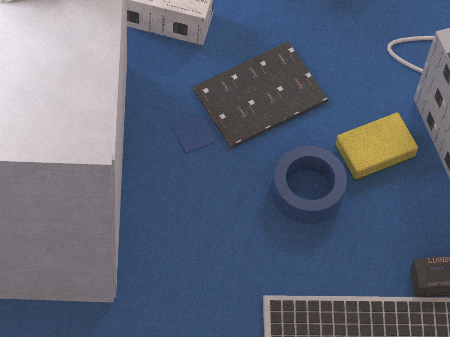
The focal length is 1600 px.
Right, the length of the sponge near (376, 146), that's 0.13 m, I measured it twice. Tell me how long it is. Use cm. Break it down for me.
Actual span ~ 13.0 cm (as stated)
So the length is 13.0 cm.
